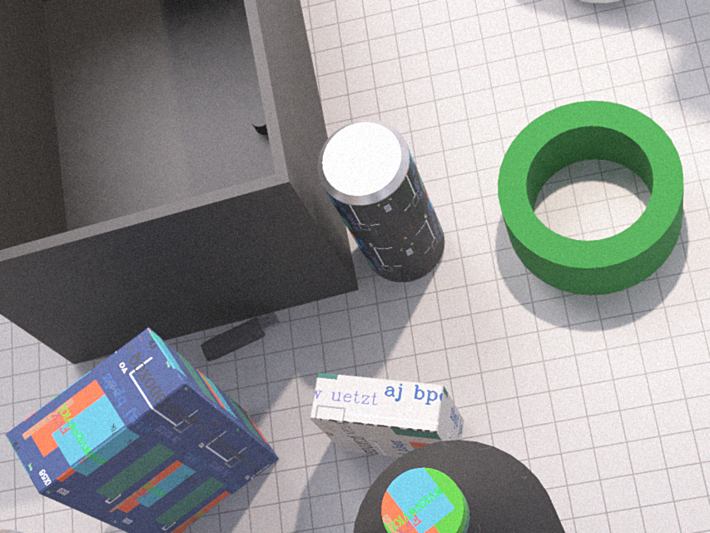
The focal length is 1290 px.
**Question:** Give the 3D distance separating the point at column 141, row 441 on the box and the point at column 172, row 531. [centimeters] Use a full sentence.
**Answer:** Going straight from the point at column 141, row 441 on the box to the point at column 172, row 531 covers 14.3 centimeters.

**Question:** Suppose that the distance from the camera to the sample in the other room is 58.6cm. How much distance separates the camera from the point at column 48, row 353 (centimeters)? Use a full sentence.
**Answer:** The depth at the point at column 48, row 353 is 87.4 centimeters.

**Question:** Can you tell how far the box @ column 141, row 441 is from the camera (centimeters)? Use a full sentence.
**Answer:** The range from the camera to the box @ column 141, row 441 is 67.4 centimeters.

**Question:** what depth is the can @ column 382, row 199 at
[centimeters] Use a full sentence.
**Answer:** The can @ column 382, row 199 sits 71.5 centimeters from the camera.

